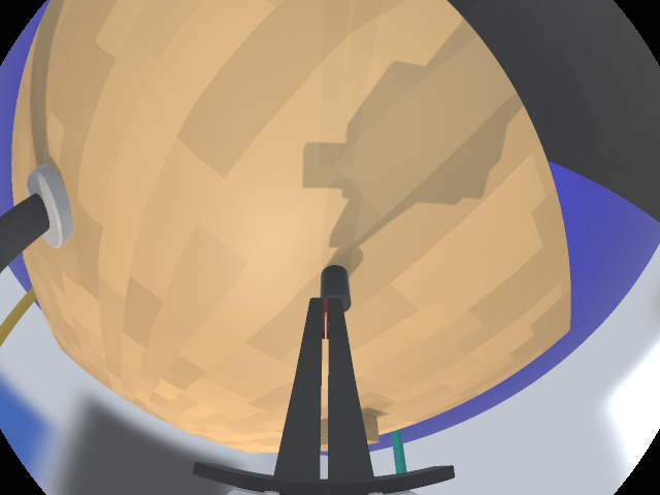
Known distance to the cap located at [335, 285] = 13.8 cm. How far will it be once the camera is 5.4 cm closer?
8.4 cm
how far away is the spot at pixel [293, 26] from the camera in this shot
8 cm
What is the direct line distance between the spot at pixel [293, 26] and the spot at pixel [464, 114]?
10.5 cm
